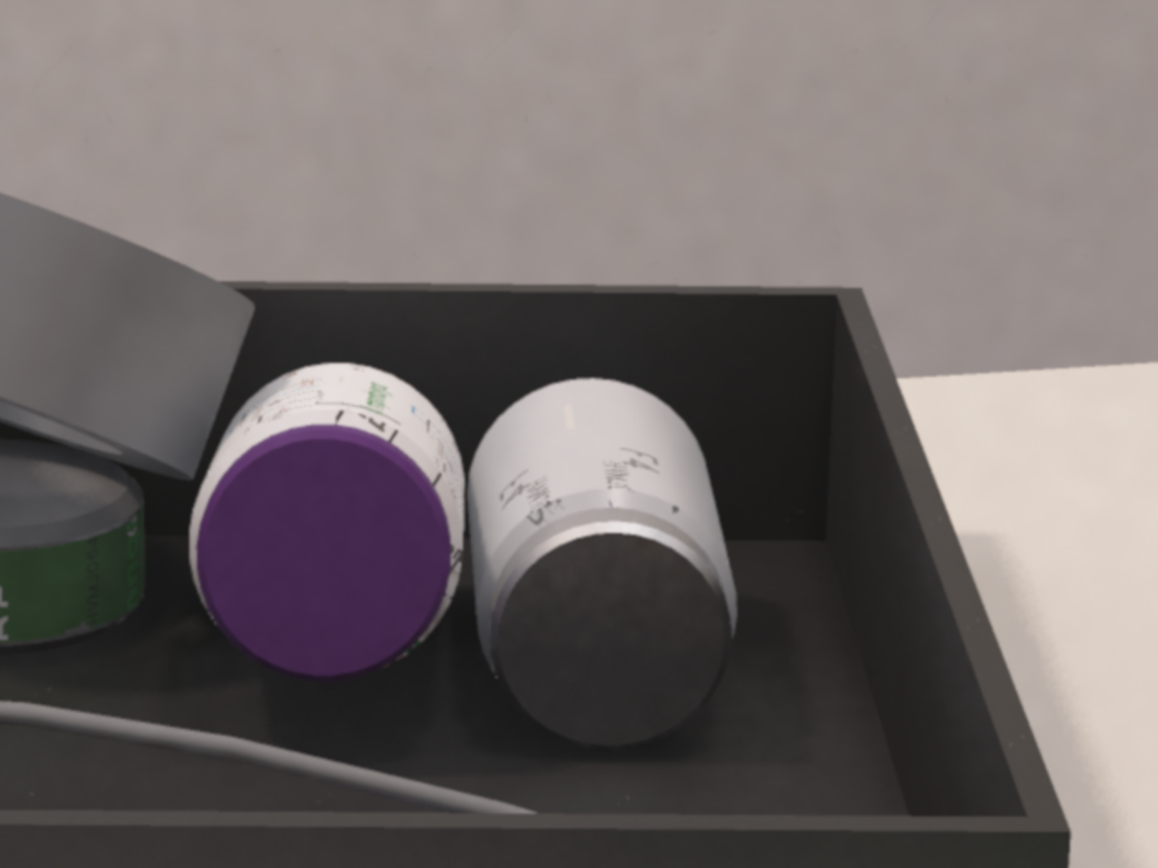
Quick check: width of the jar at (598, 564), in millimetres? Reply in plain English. The true width of the jar at (598, 564) is 62 mm.
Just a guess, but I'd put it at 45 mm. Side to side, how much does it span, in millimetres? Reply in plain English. Measured across, the jar at (598, 564) comes to 62 mm.
